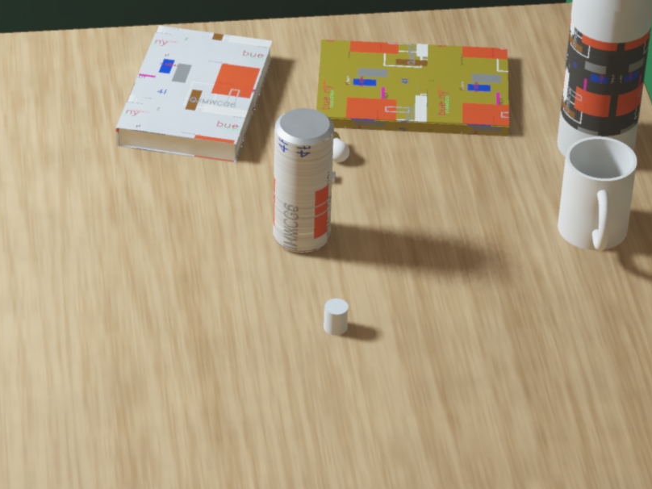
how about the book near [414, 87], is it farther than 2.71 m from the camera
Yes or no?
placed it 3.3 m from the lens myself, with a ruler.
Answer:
yes
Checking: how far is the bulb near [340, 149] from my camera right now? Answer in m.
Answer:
3.18 m
